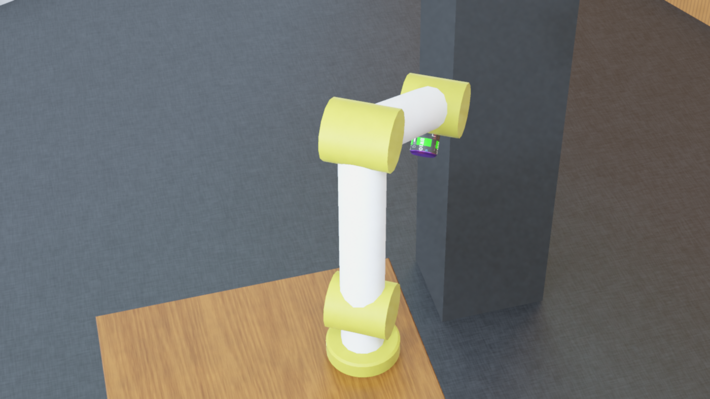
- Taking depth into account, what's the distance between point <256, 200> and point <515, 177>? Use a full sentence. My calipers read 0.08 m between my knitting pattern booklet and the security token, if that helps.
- The 3D distance between point <256, 200> and point <515, 177> comes to 1.01 m.
